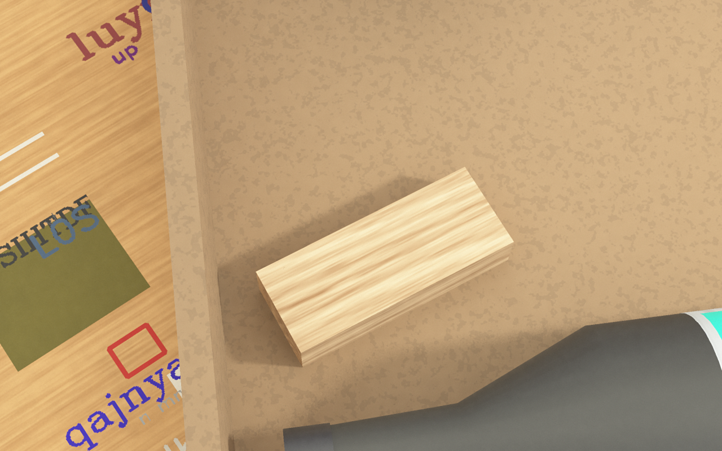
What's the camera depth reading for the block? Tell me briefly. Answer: It's about 0.484 m away.
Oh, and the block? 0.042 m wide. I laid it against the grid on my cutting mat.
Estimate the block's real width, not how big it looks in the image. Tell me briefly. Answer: I'll go with the given 0.042 m.
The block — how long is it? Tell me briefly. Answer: 0.098 m end to end.
